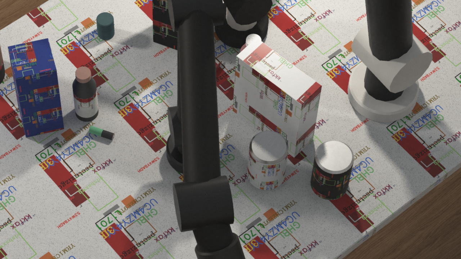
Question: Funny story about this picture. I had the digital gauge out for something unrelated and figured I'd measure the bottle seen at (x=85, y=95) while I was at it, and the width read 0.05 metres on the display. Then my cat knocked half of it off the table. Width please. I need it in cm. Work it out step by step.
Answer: Actual size ≈ 5.0 cm (as stated)
No estimate is needed, so the answer is 5.0 cm.
